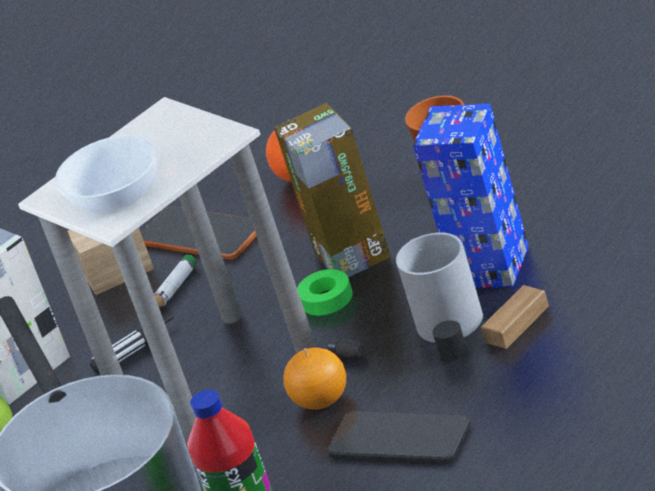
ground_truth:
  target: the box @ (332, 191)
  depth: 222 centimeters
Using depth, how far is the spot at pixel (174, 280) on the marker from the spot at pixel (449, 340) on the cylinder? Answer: 30 centimeters
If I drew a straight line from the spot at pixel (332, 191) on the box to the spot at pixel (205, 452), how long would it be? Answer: 33 centimeters
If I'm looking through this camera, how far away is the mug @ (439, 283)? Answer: 212 centimeters
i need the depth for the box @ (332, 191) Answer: 222 centimeters
